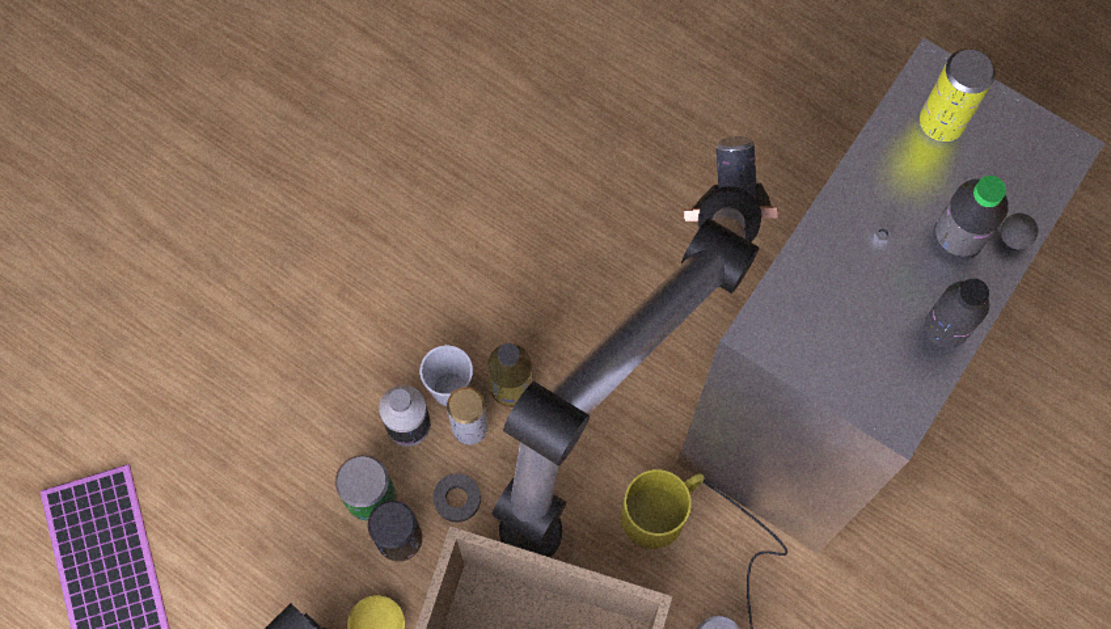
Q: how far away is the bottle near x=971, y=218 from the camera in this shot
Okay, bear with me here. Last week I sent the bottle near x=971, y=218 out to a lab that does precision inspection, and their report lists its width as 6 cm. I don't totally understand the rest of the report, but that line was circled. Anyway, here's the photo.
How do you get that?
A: True size = 6.0 cm (your figure)
Opposite edges: (950, 201), (992, 232)
Apparent size = sqrt((992 - 950)**2 + (232 - 201)**2) = 52 px
Focal length ~ 1600 px
Depth = focal length * true size / apparent size = 1600 * 6.0 / 52 = 184.6 cm
